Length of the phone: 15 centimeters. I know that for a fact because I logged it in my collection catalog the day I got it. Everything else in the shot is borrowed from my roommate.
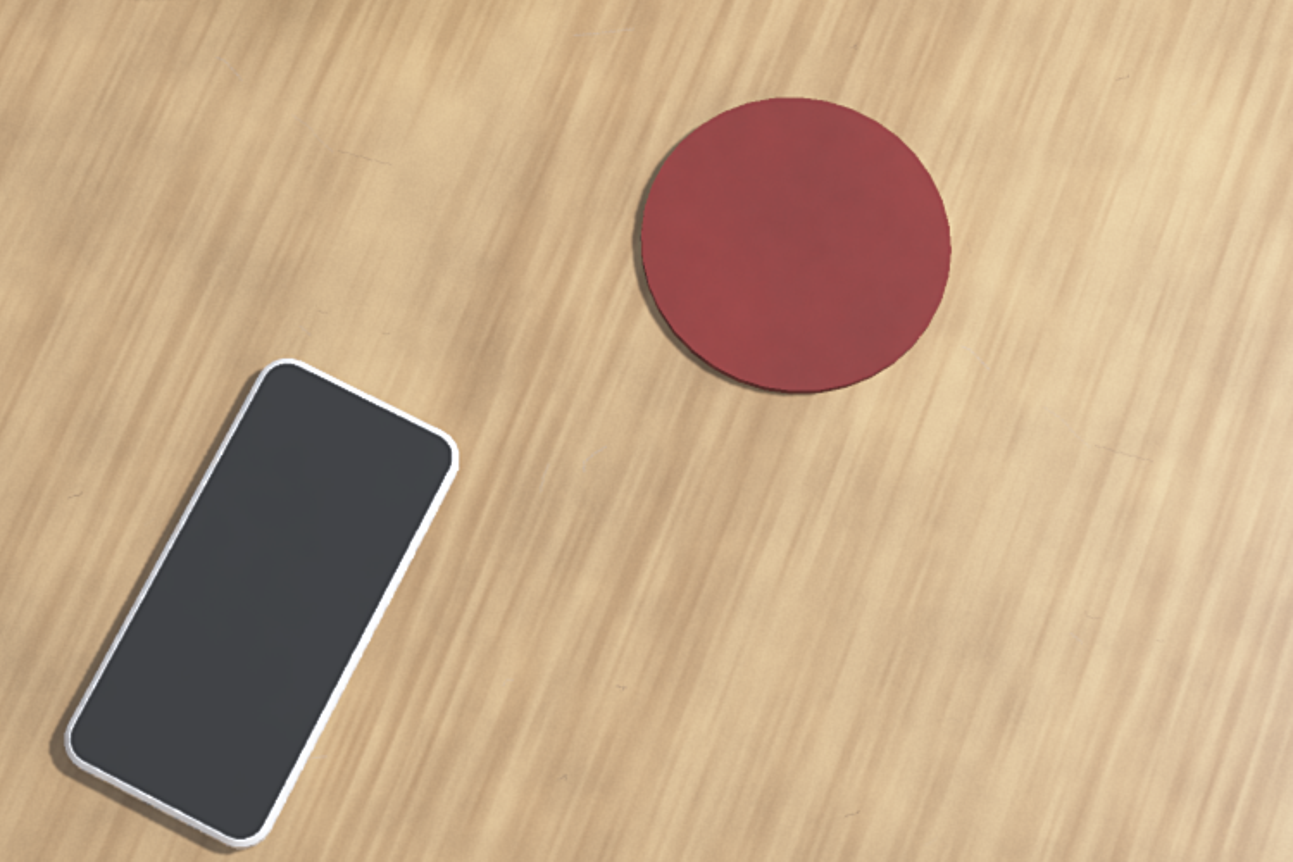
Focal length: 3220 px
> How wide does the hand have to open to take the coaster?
10.3 centimeters.
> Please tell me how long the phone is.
15 centimeters.
